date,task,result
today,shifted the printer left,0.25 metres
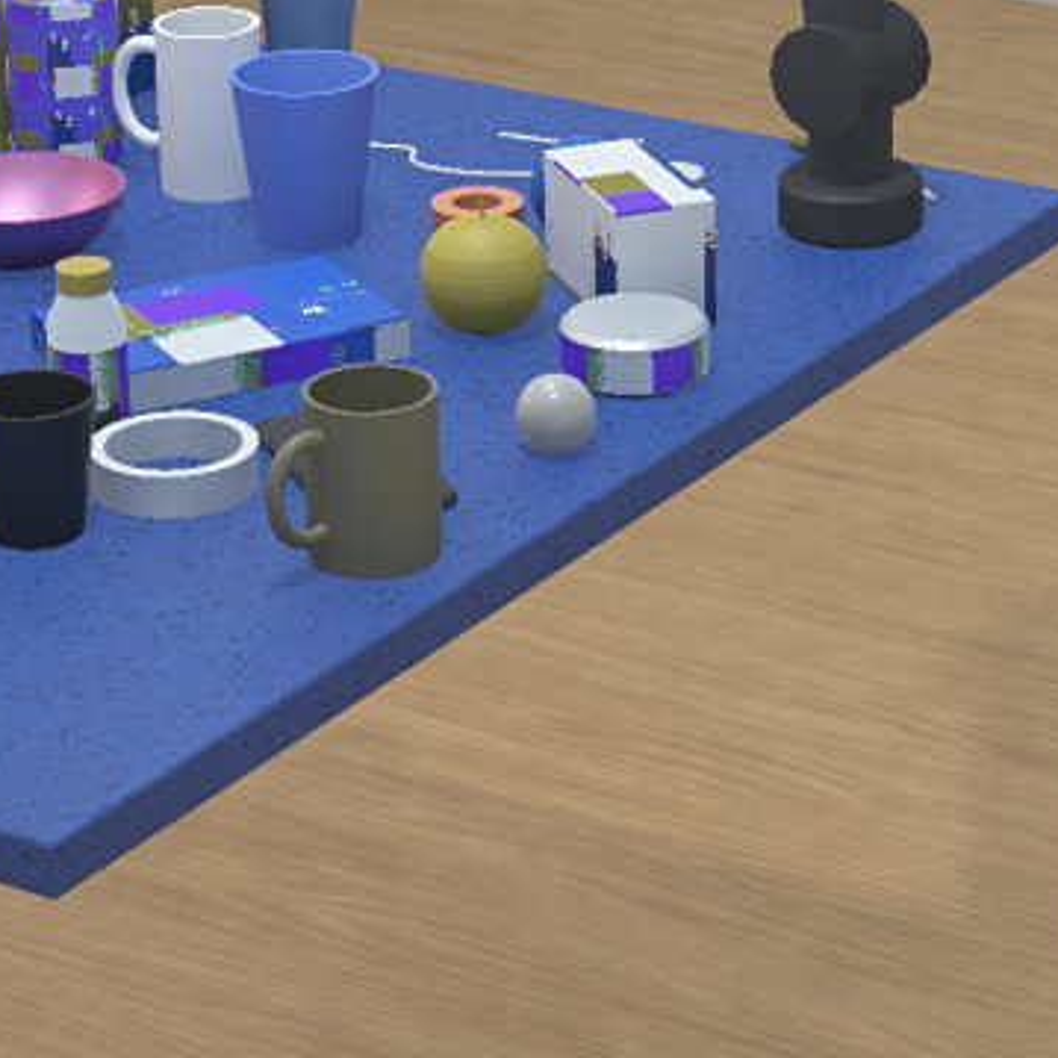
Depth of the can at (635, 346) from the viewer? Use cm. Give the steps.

Actual span ≈ 8.3 cm
Opposite edges: (561, 344), (708, 344)
Span in the image = 708 − 561 = 147 px
Focal length ≈ 4660 px
Distance from the camera = focal length × actual span ÷ span in the image = 4660 × 8.3 ÷ 147 = 263.1 cm
